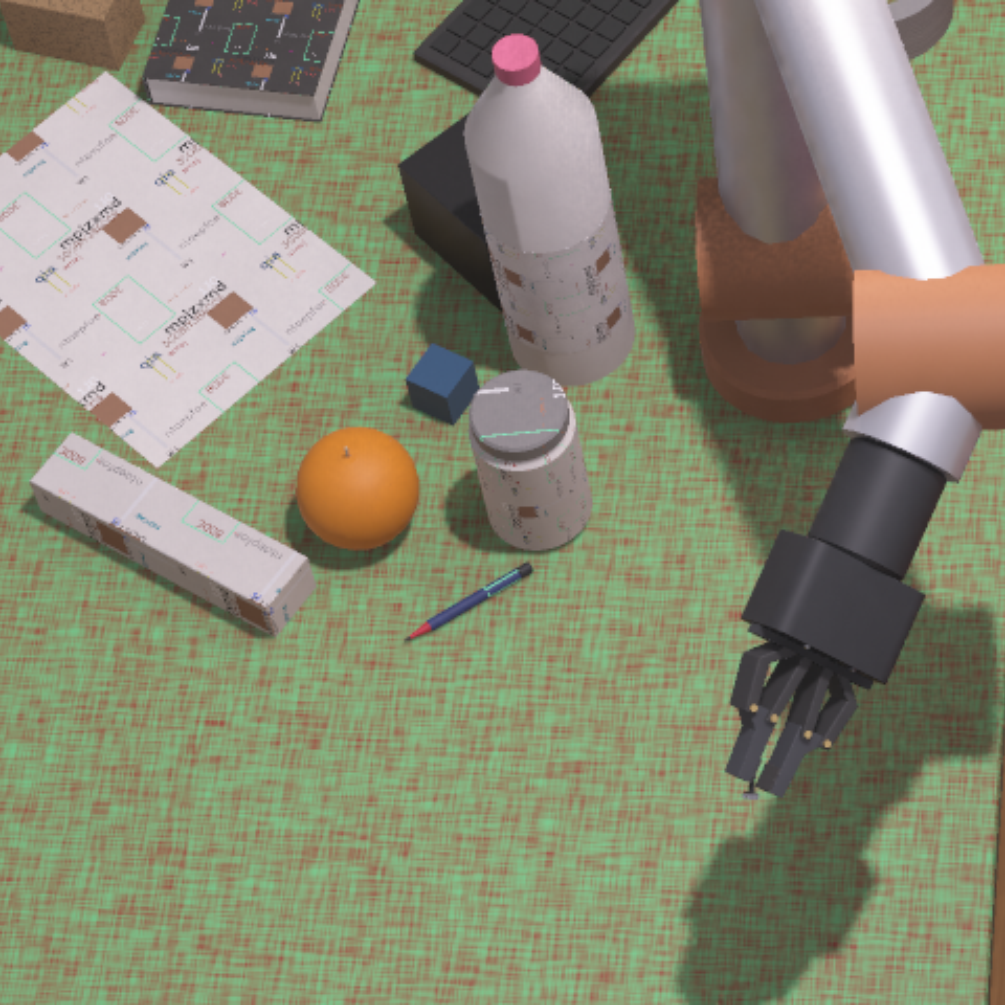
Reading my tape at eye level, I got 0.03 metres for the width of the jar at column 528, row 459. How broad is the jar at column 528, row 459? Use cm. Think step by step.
Physical size ≈ 3.0 cm, as given
There's nothing to calculate: the width is 3.0 cm.
